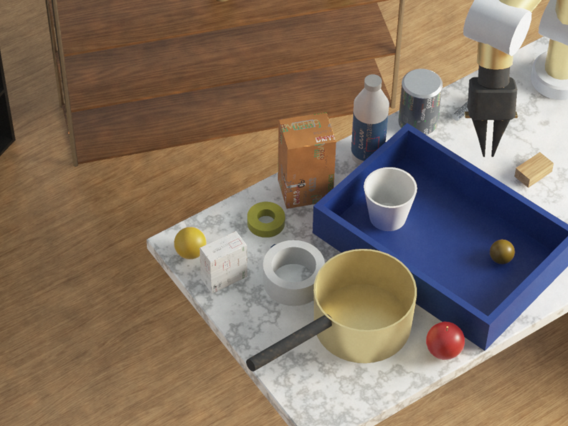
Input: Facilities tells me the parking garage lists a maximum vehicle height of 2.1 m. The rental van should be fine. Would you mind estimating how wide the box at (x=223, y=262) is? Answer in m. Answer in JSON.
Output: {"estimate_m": 0.1}
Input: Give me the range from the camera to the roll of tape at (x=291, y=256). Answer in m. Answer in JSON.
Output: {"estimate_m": 2.9}
